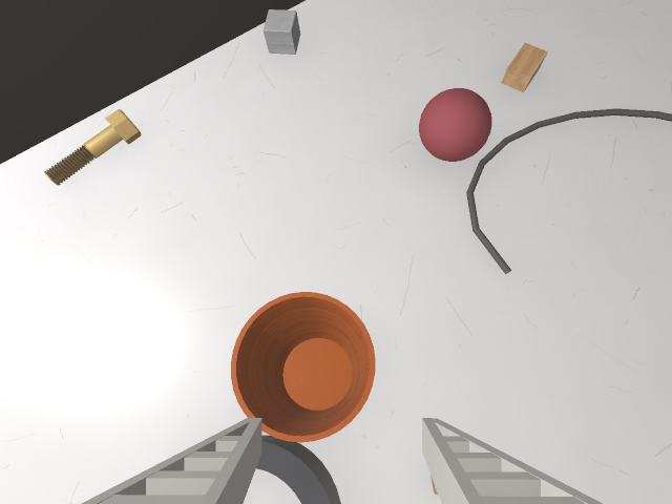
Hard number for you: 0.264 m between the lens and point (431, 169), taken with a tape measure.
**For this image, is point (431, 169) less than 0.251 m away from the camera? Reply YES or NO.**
NO

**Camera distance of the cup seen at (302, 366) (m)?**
Depth: 0.222 m.

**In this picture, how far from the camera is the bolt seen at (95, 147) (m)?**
The depth is 0.272 m.

